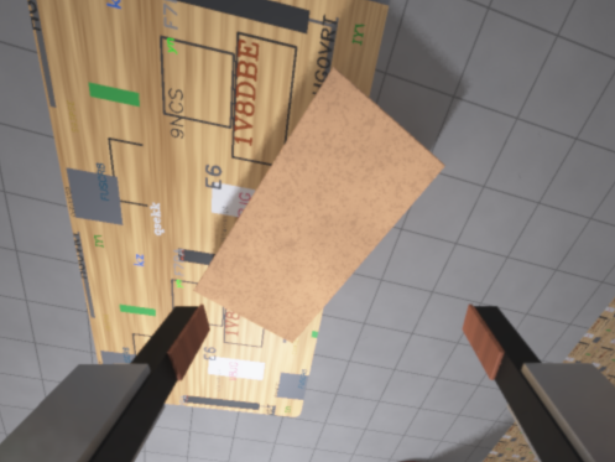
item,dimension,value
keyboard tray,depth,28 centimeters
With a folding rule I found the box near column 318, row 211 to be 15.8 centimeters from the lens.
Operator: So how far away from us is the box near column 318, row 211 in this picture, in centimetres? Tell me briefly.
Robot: Along the camera's viewing axis, the box near column 318, row 211 is 15.8 centimeters out.
